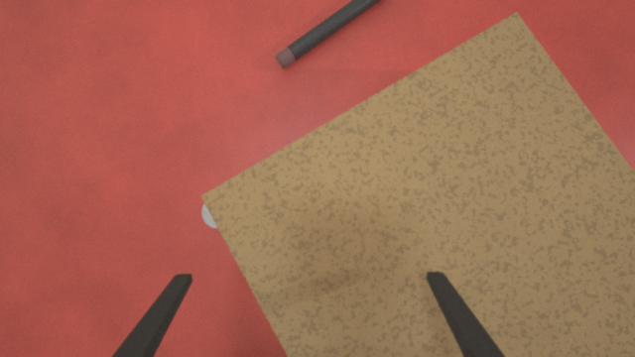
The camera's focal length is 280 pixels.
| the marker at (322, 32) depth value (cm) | 19 |
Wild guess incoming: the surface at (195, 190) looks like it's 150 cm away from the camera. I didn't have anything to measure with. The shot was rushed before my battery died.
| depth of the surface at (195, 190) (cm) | 19 |
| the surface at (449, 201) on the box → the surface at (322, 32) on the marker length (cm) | 14 |
